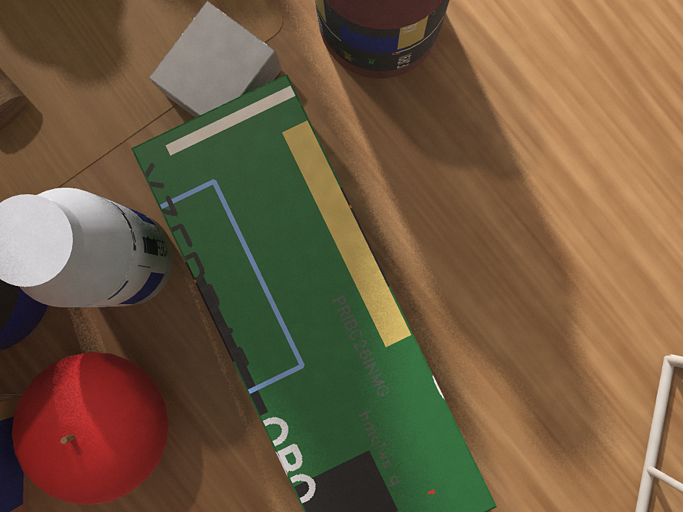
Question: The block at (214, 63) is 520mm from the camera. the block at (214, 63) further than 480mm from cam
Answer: yep

